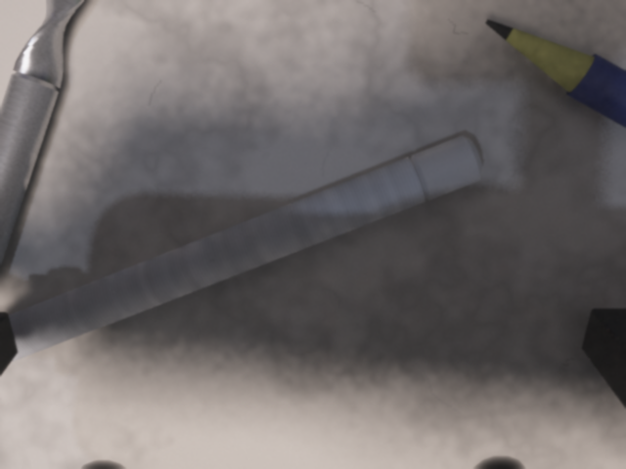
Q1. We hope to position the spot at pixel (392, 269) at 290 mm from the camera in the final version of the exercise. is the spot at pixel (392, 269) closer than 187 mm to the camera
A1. Yes.

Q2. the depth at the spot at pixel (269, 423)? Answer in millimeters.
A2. 111 mm.

